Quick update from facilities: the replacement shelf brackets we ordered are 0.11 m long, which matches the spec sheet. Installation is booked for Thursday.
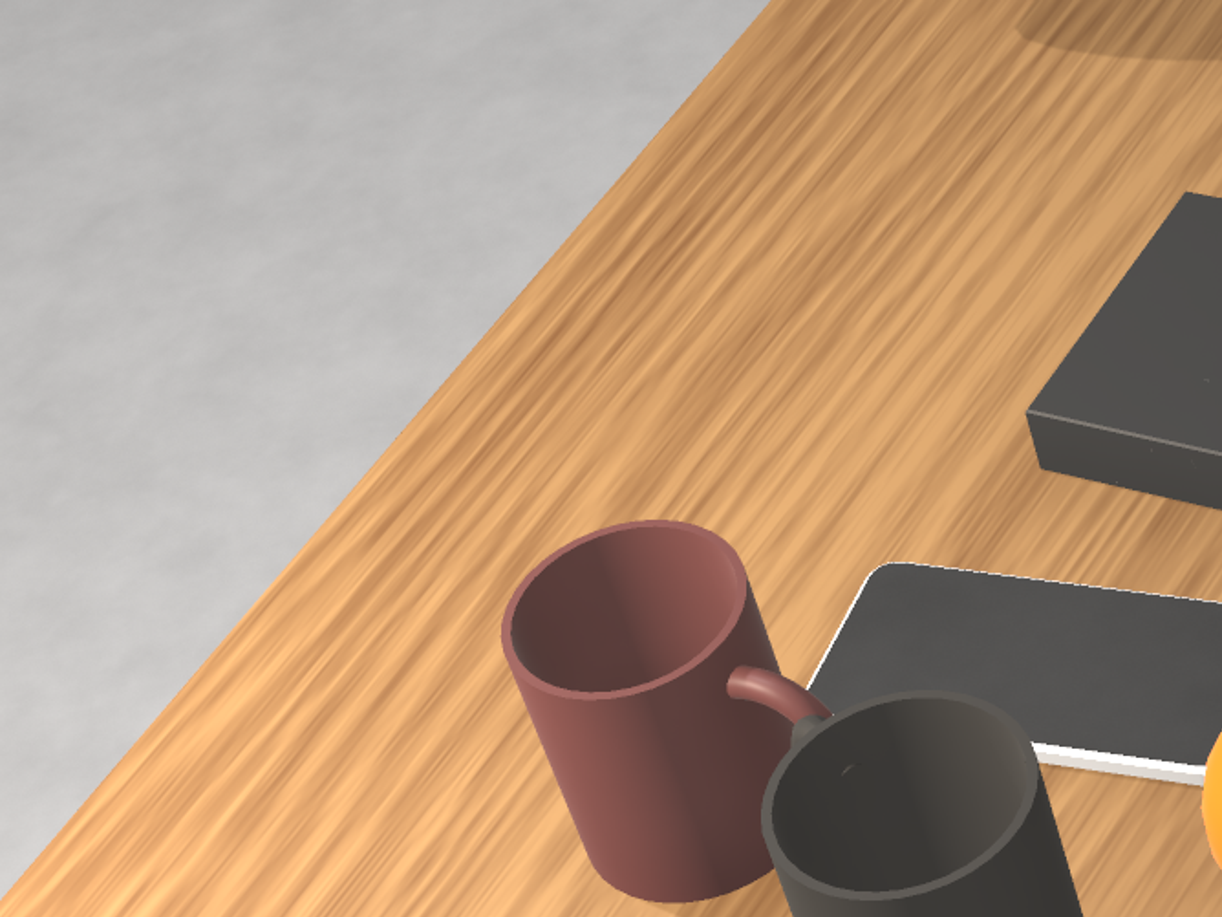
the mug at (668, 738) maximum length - 0.12 m
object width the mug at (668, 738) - 0.08 m
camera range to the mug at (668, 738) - 1.2 m
